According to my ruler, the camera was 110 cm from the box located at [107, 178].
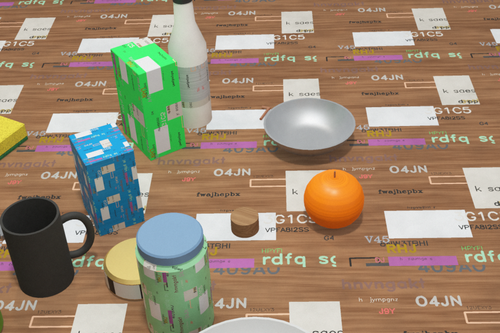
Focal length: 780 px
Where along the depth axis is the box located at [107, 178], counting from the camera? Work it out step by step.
Depth ≈ 110.0 cm (your figure)
No estimate is needed, so the answer is 110.0 cm.
